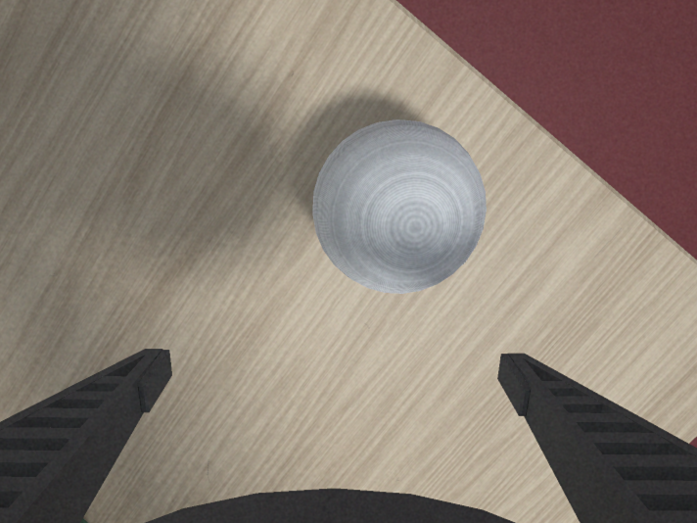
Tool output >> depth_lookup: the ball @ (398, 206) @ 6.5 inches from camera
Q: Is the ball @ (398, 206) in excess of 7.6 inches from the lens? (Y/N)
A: N.
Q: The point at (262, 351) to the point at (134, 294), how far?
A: It comes to 2.9 inches.
